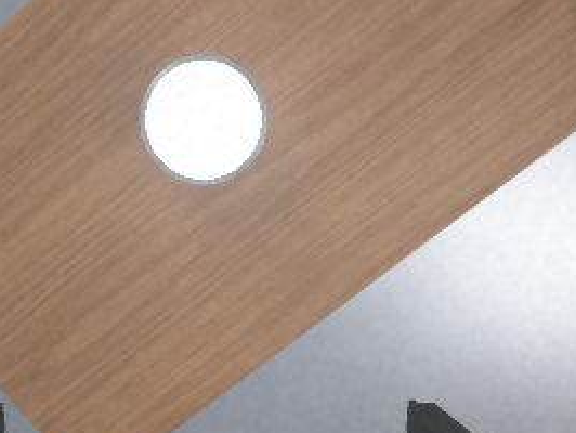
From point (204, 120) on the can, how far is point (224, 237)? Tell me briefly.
About 14 centimeters, straight-line.
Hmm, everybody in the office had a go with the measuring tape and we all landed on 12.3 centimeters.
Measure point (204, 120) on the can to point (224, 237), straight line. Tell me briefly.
12.3 centimeters
